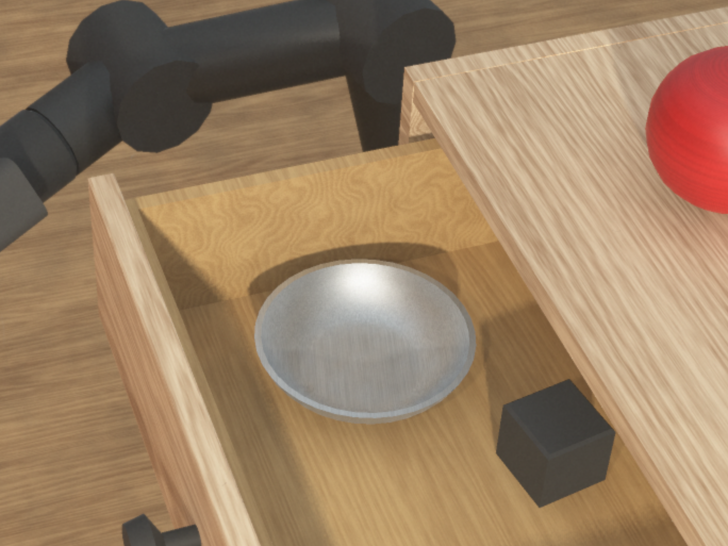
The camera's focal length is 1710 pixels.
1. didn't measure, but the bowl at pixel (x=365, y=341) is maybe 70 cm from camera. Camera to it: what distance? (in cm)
81 cm
